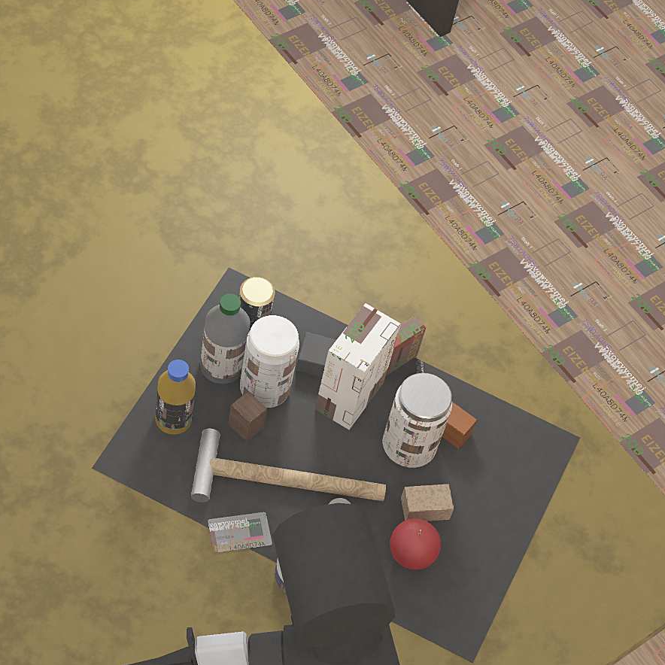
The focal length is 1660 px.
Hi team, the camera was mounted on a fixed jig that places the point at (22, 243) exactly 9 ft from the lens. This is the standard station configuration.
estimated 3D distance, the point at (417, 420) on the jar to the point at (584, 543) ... 1 ft
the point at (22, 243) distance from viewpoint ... 9 ft
